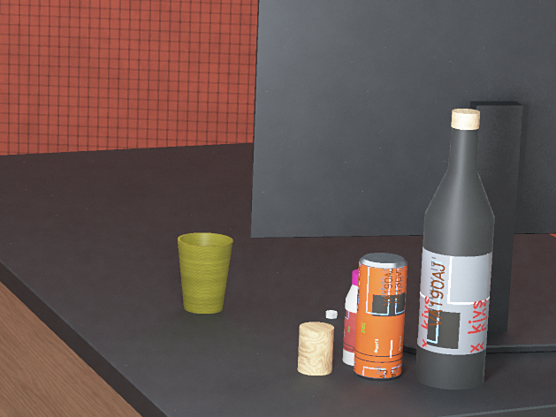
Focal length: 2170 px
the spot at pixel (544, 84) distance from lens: 2.5m
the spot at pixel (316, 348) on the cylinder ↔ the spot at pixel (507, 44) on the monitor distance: 0.4m
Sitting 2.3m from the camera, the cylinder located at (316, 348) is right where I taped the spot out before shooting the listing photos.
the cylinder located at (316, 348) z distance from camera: 2.3m
